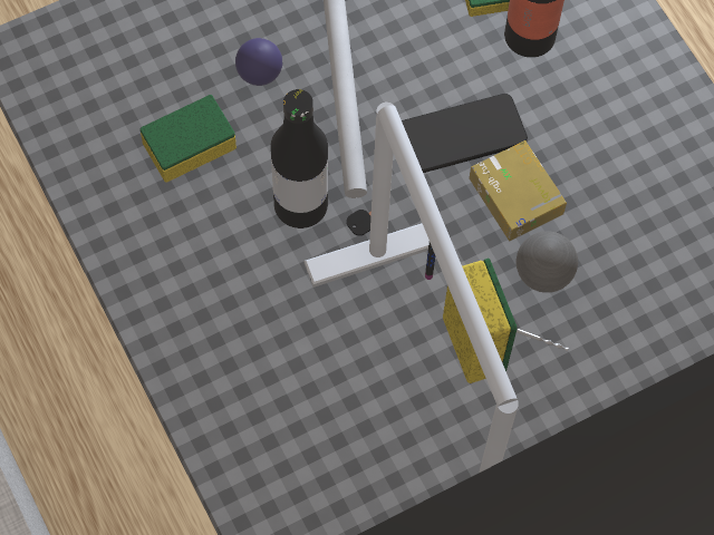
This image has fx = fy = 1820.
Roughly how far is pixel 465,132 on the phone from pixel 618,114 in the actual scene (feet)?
0.6

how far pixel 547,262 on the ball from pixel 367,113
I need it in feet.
1

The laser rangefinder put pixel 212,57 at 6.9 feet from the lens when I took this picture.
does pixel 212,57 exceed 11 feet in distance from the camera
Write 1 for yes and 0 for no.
0

